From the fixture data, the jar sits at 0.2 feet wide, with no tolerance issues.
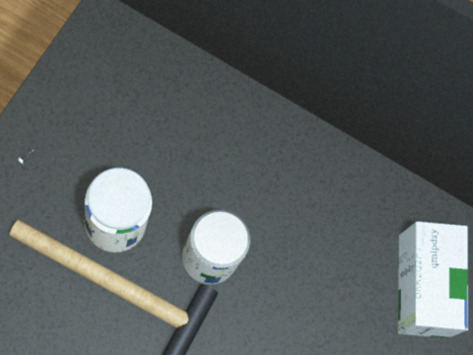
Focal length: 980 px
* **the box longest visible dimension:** 0.4 feet.
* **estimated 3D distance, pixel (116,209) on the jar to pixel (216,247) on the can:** 0.3 feet.
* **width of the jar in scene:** 0.2 feet.
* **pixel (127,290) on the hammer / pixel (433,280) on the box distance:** 1 foot.
